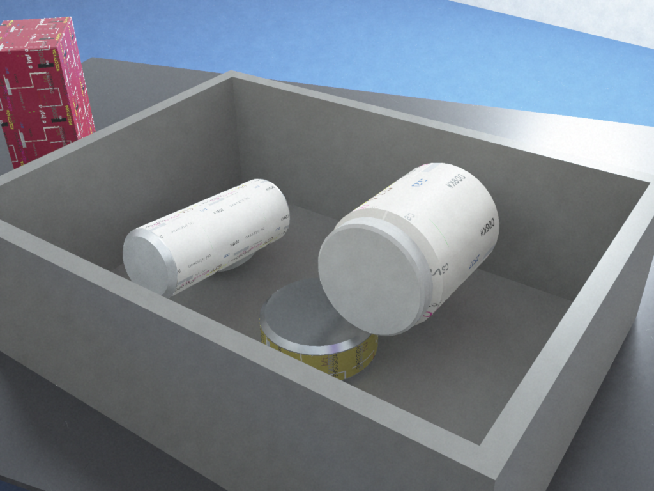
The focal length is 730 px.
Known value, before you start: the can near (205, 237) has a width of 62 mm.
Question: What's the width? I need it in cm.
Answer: 6.2 cm

